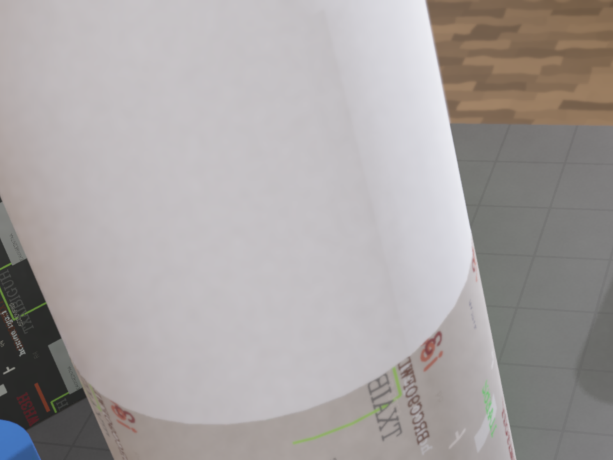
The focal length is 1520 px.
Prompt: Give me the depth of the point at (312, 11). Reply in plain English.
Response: Approximately 24.3 centimeters.

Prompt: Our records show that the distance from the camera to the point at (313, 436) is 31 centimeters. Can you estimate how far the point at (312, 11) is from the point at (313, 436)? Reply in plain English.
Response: 9.4 centimeters

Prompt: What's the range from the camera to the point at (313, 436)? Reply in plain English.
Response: The camera is 31 centimeters from the point at (313, 436).

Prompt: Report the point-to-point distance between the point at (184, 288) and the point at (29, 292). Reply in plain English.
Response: 26.8 centimeters

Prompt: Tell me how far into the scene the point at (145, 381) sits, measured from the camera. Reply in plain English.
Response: Depth: 30.6 centimeters.

